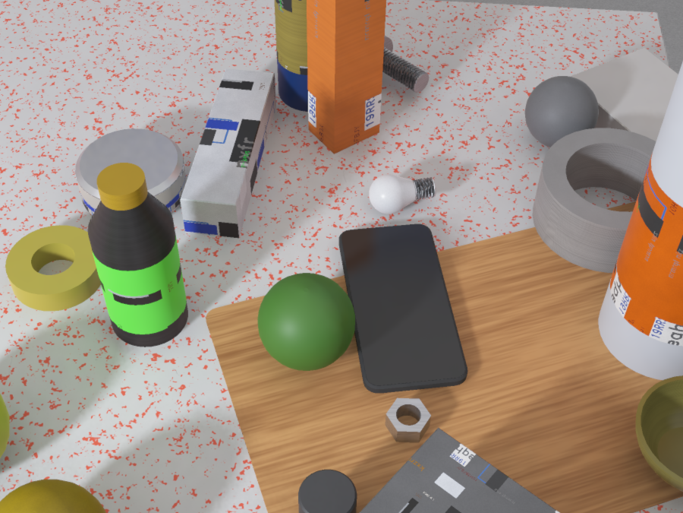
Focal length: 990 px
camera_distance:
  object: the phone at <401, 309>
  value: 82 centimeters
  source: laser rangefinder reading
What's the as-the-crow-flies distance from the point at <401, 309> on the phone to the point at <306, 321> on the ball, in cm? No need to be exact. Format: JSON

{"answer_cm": 11}

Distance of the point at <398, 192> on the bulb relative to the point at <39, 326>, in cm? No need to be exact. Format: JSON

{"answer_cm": 33}

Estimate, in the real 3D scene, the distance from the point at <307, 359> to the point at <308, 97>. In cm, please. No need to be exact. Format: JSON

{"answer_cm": 31}

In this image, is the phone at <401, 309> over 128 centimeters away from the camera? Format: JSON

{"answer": false}

